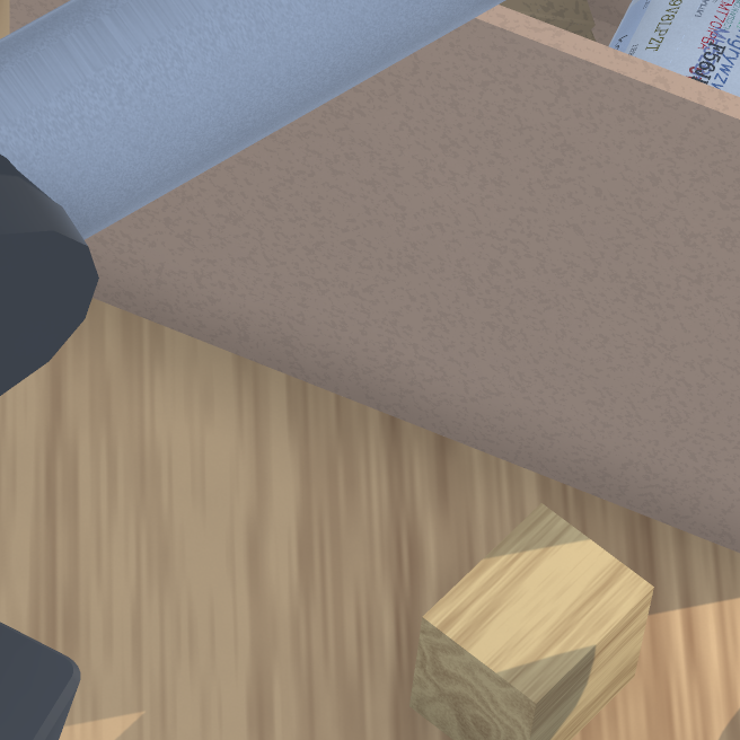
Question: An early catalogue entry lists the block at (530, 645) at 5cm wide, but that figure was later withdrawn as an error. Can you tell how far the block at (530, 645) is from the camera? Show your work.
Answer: Actual span: about 8.1 cm
Edges: (443, 732), (616, 558)
Span in the image = sqrt((616 - 443)^2 + (732 - 558)^2) = 245 px
Focal length: about 4680 px
Depth = focal length * actual span / span in the image = 4680 * 8.1 / 245 = 154.7 cm
